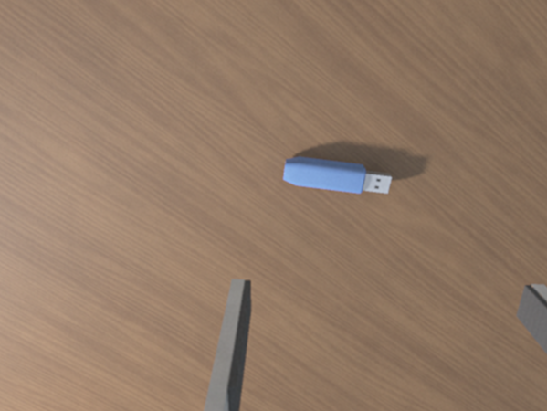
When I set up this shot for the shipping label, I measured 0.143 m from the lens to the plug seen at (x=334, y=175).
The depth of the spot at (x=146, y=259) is 0.173 m.
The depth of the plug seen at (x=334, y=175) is 0.143 m.
